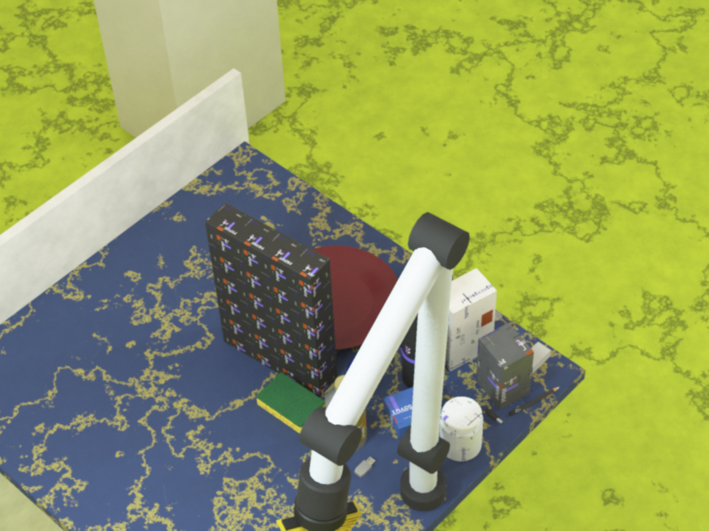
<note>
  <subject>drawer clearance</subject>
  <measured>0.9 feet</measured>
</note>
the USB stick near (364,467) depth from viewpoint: 8.1 feet
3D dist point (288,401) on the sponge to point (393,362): 0.7 feet
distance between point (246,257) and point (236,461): 1.2 feet
